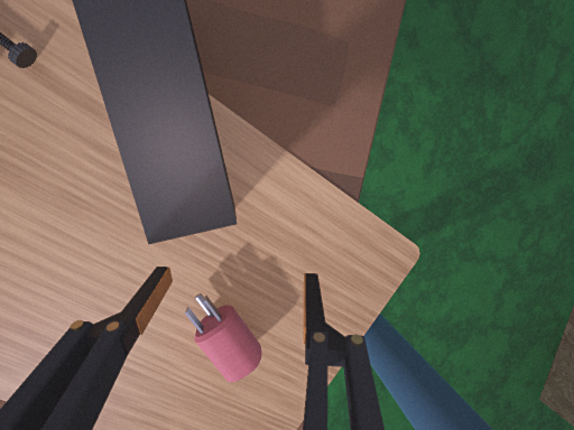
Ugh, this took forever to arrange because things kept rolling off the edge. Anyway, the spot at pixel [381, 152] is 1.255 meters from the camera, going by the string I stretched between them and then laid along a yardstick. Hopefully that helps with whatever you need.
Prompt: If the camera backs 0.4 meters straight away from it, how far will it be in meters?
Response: 1.655 meters

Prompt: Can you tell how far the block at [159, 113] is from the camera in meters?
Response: approx. 0.15 meters

